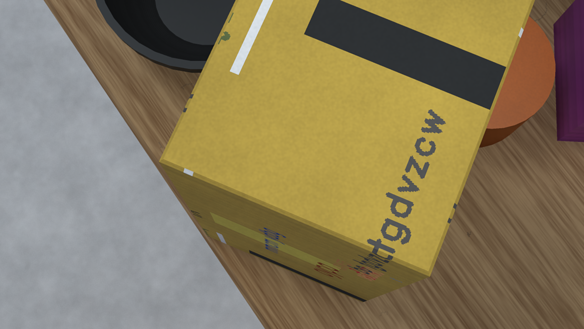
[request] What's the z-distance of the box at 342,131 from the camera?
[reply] 16.7 cm
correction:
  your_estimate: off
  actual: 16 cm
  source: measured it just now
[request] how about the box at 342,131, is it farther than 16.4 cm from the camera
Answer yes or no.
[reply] no
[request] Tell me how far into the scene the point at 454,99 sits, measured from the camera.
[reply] 16.2 cm
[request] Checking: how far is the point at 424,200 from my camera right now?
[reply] 15.7 cm
